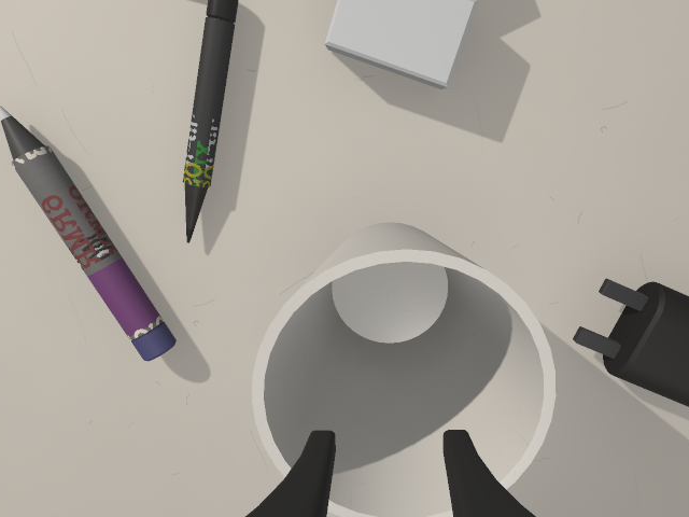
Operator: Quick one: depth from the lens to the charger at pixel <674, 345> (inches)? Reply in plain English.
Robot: About 8.5 inches from the camera.
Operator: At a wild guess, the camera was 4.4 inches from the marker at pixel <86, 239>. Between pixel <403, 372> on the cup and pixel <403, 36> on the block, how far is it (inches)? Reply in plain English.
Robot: 4.8 inches or so.
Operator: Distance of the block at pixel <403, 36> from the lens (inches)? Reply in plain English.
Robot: Roughly 7.8 inches.
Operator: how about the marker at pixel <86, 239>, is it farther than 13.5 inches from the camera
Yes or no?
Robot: no
